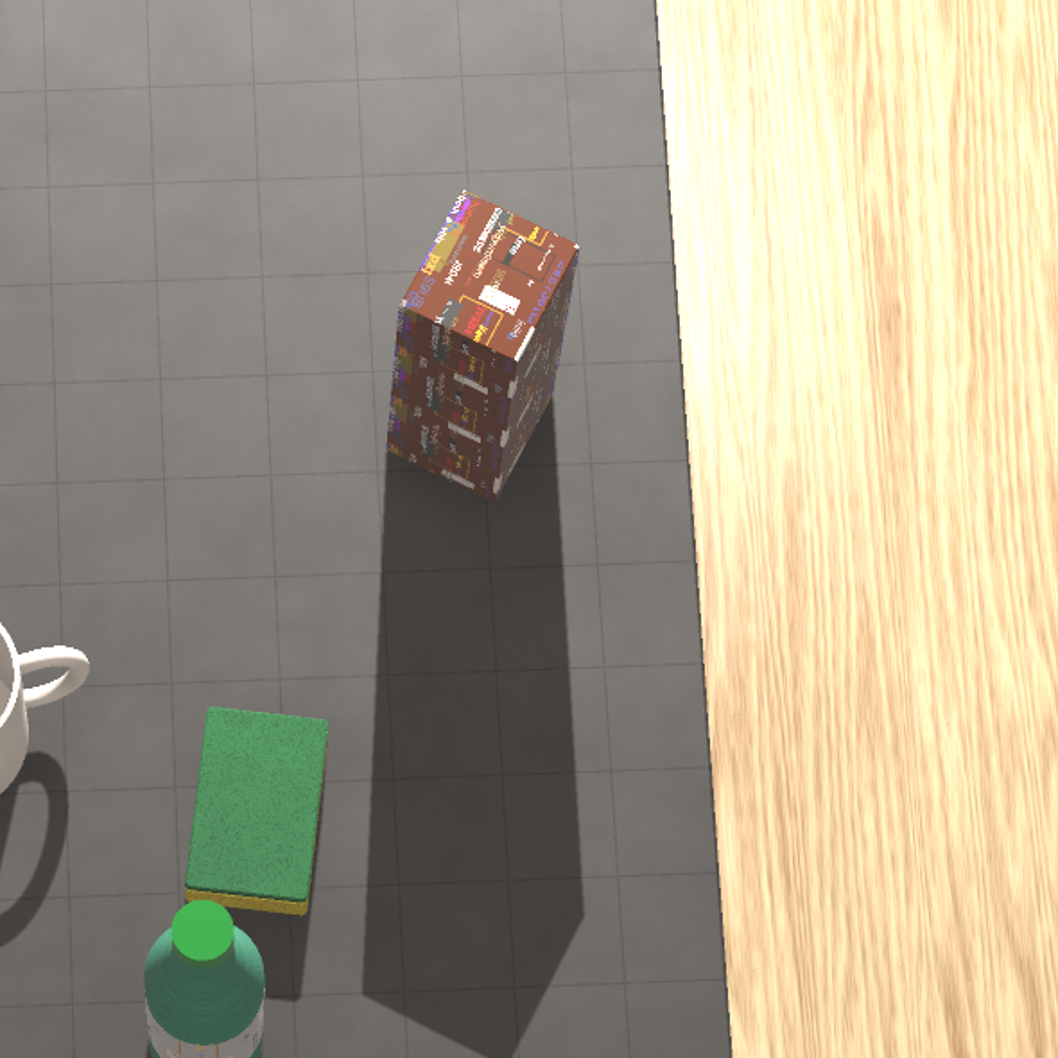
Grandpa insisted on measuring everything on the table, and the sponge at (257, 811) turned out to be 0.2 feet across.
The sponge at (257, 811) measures 0.2 feet across.
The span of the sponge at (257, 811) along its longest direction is 0.3 feet.
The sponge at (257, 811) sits 7.6 feet from the camera.
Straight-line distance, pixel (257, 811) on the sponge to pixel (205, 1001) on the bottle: 0.6 feet.
